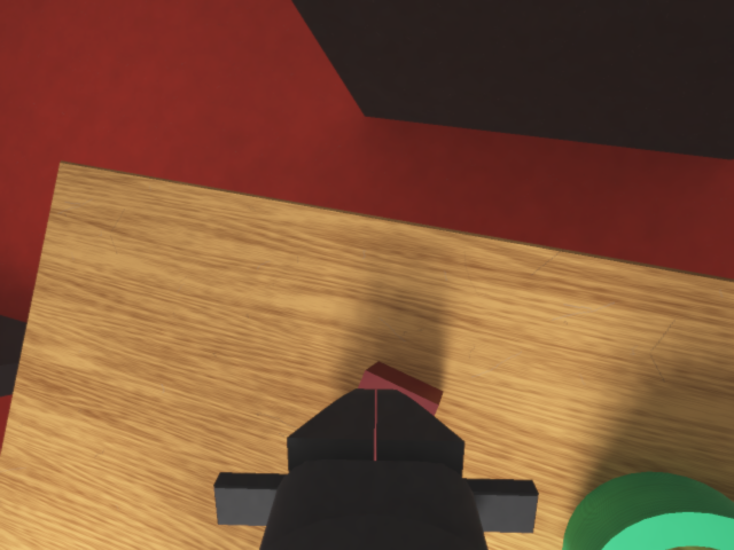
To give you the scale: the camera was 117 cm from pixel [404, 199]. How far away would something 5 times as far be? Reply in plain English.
It works out to 585 cm.

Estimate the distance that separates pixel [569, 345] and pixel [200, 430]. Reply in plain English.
The 3D distance between pixel [569, 345] and pixel [200, 430] comes to 28 cm.

